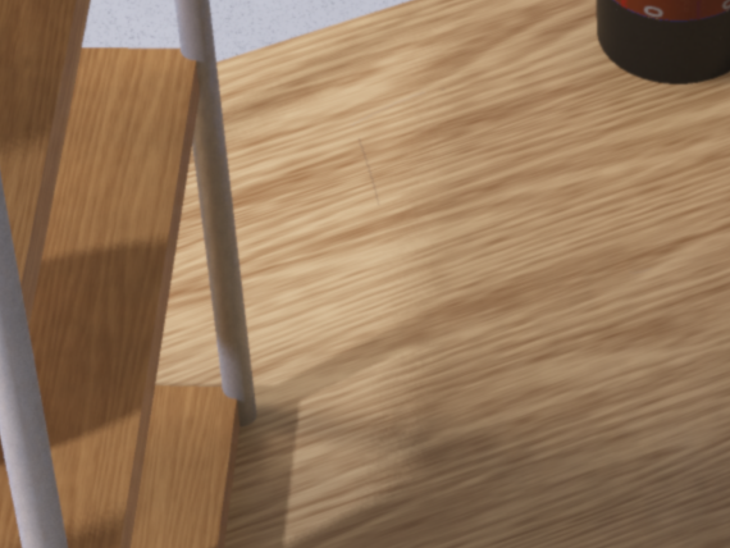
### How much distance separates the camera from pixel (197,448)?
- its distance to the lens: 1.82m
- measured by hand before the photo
1.82m

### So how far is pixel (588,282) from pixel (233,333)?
0.22m

